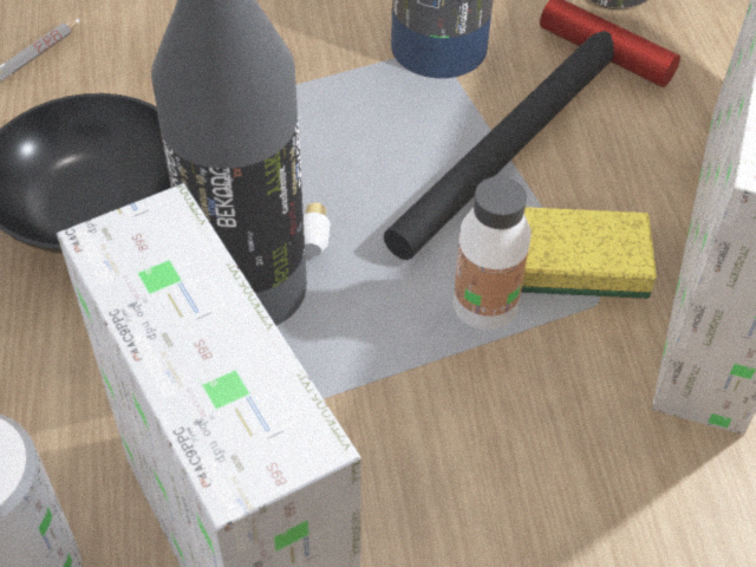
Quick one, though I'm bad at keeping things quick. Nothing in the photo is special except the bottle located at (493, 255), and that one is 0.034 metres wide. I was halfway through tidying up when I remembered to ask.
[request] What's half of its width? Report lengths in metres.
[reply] 0.017 metres
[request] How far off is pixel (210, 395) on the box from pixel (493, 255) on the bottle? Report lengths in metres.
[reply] roughly 0.223 metres
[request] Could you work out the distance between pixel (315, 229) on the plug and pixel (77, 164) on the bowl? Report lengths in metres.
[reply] roughly 0.158 metres
